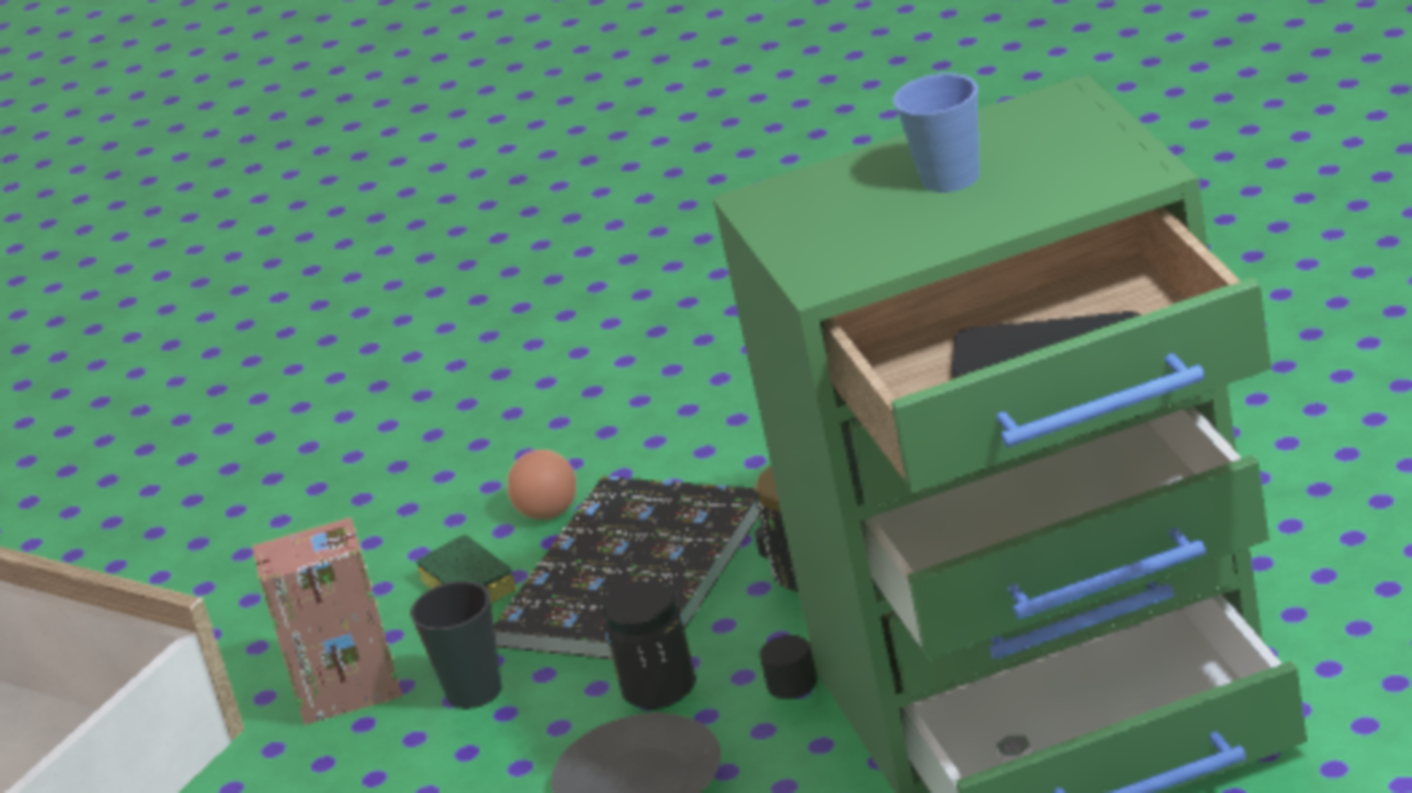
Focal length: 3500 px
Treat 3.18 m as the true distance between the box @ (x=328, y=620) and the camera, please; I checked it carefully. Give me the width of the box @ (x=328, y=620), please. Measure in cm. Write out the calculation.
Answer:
Distance from the camera = 318.0 cm (your figure)
Endpoints: (276, 636), (376, 607)
Size in the image = √((376 − 276)² + (636 − 607)²) = 104 px
Physical size = distance from the camera × size in the image ÷ focal length = 318.0 × 104 ÷ 3500 = 9.4 cm
